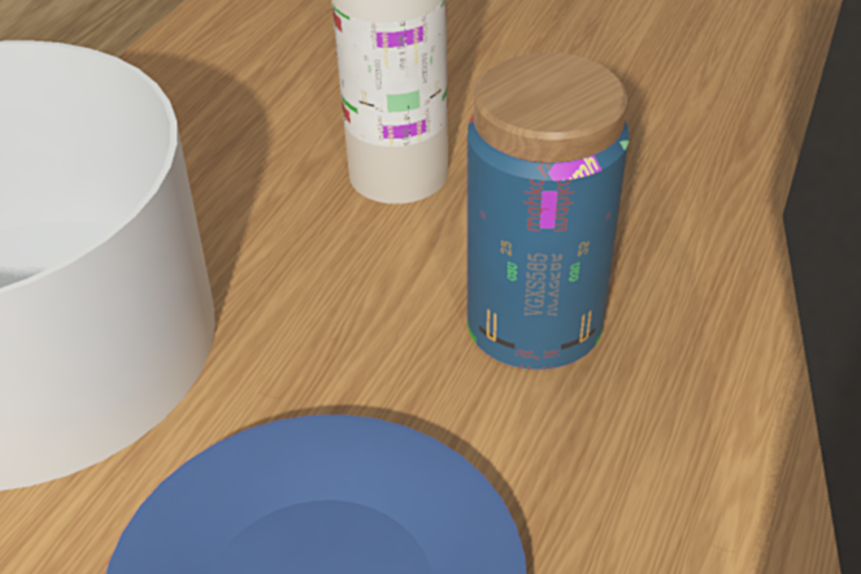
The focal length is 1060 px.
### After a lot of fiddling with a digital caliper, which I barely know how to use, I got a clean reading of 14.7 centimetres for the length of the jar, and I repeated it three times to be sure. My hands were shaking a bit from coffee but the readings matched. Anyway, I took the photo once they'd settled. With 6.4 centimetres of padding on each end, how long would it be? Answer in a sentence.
That comes to 27.5 centimetres.

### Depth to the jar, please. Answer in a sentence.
The depth is 44.8 centimetres.

